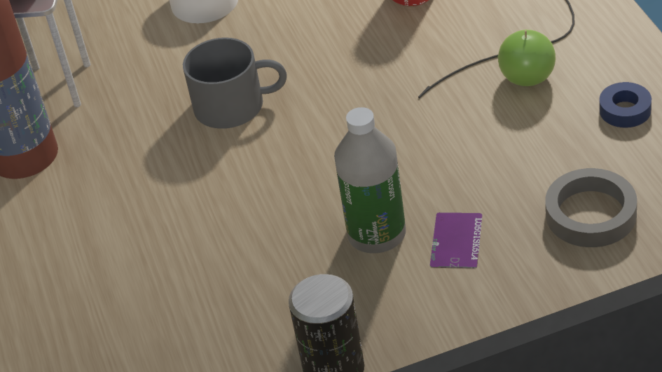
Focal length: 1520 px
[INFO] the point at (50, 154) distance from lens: 1.92 m
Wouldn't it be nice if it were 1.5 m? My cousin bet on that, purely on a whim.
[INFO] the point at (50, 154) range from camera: 1.92 m
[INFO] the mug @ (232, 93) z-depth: 1.9 m
